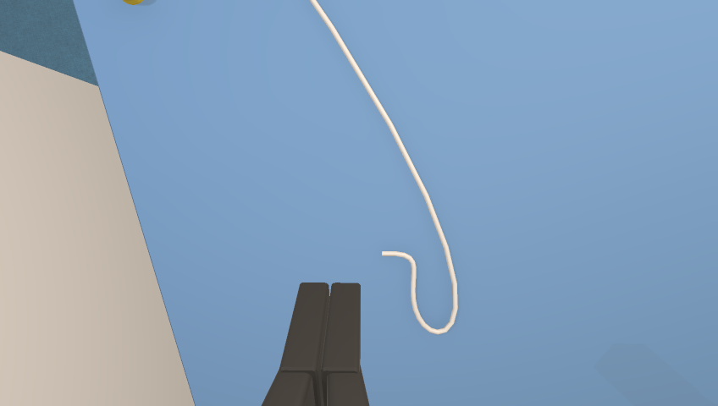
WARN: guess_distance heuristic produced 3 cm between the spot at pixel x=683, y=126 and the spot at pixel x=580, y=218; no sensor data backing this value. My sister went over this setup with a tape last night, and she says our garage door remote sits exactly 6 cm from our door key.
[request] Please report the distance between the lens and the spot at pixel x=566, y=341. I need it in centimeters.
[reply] About 34 cm
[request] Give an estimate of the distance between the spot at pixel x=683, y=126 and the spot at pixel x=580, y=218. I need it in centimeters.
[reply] About 13 cm
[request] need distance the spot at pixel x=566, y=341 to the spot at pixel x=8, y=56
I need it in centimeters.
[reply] About 90 cm
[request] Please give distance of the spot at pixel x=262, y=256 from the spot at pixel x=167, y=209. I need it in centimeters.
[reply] About 10 cm
